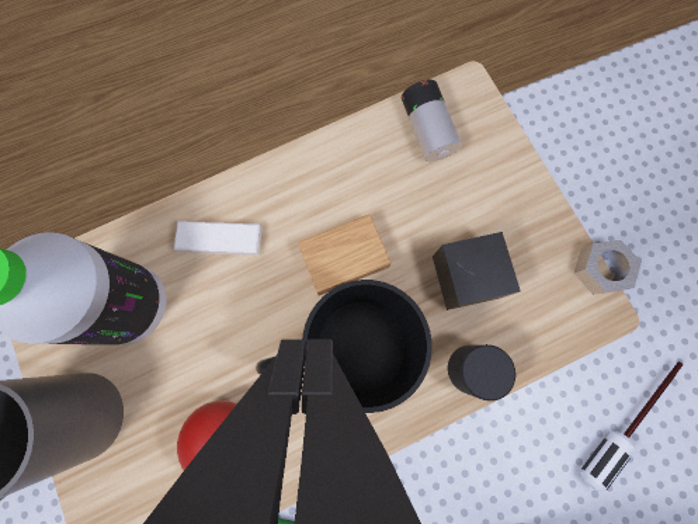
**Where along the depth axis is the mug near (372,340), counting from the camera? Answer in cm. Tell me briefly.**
Looks like 38.1 cm.

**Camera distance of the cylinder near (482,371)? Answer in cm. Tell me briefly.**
33.3 cm.

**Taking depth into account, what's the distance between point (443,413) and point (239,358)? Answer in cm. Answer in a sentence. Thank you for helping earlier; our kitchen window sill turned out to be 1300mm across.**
They're about 16.6 cm apart.

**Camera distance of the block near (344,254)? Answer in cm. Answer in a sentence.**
It's 37.5 cm away.

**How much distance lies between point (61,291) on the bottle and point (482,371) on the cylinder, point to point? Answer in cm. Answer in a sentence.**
It's about 26.9 cm.

